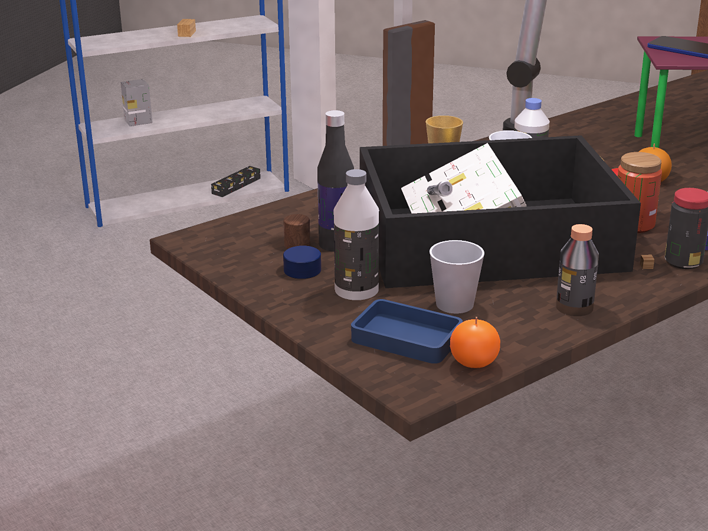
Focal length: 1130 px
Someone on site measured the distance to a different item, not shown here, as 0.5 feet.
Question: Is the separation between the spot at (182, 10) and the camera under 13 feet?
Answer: no

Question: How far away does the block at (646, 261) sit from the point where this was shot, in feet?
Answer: 5.9 feet

